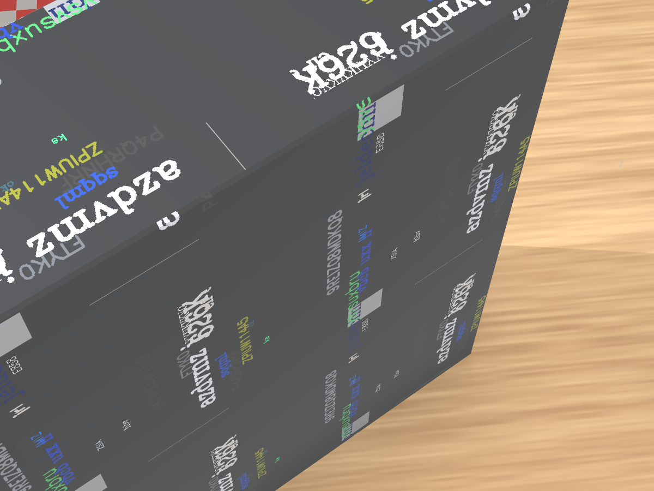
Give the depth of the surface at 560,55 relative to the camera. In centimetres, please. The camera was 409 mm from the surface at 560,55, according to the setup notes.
40.9
